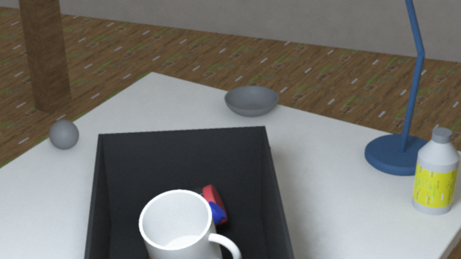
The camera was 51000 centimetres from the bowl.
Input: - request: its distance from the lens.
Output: I think there's been a mix-up: it looks like 176.8 centimetres, not 51000 centimetres.
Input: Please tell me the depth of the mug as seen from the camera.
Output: approx. 112.4 centimetres
